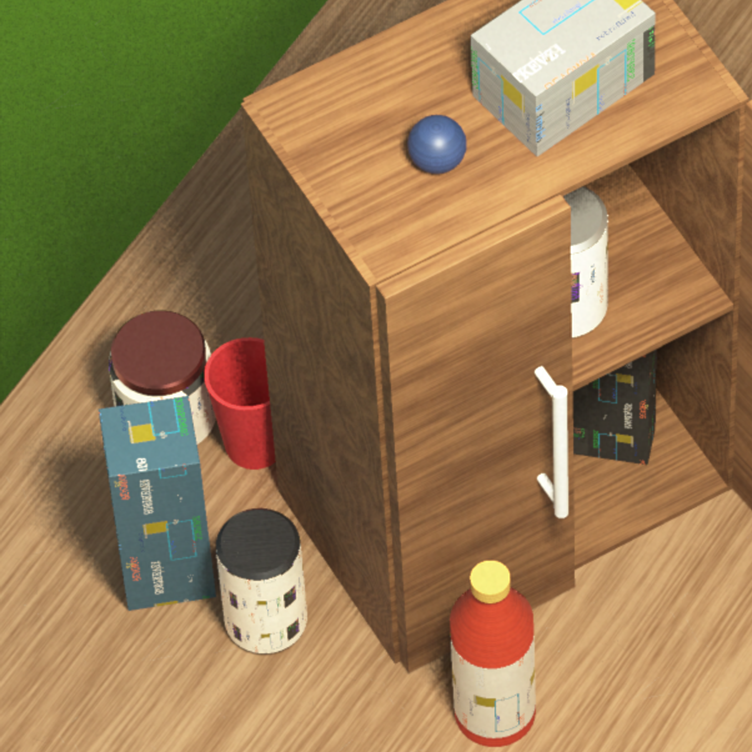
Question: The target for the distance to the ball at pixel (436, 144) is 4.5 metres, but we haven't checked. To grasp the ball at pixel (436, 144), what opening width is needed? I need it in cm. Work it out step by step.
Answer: Distance ≈ 391.9 cm
Edge pixels: (407, 144), (466, 144)
Apparent size = 466 − 407 = 59 px
Focal length ≈ 5460 px
True size = distance × apparent size ÷ focal length = 391.9 × 59 ÷ 5460 = 4.2 cm
